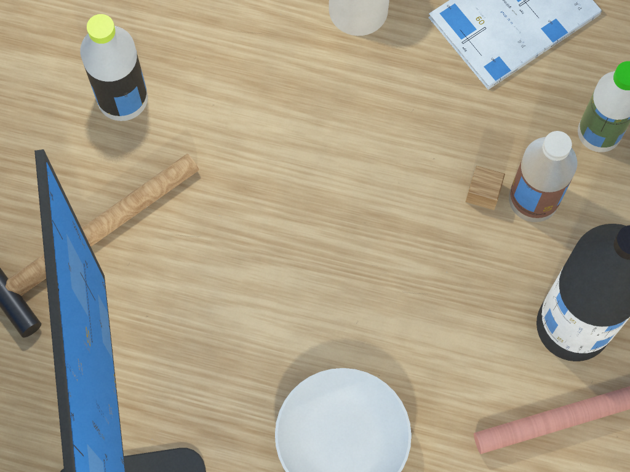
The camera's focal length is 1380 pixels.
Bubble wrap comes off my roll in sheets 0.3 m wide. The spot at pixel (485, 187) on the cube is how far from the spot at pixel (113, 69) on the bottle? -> Around 0.45 m
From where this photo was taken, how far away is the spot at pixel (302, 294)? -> Around 1.62 m
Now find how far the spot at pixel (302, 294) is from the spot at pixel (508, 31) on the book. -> Around 0.43 m
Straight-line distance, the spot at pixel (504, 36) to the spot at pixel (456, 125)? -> Around 0.13 m
